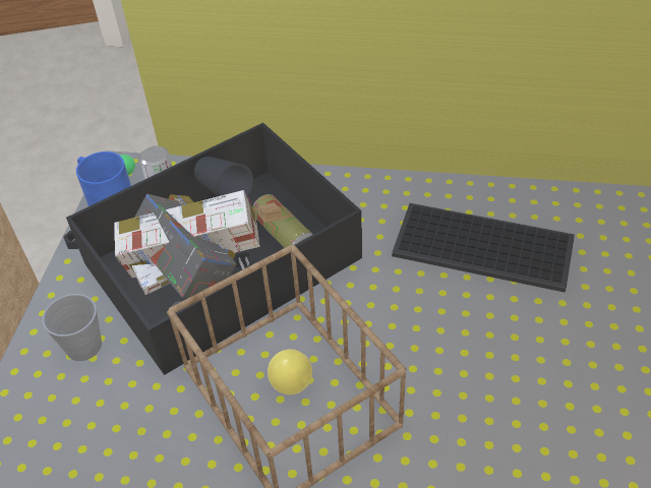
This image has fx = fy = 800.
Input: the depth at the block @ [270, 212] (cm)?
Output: 138.5
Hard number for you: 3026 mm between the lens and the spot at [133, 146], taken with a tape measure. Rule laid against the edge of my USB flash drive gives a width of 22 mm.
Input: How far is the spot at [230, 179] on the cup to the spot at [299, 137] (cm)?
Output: 49.6
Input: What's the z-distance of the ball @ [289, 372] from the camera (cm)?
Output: 118.5
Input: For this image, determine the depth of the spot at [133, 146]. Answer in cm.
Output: 302.6
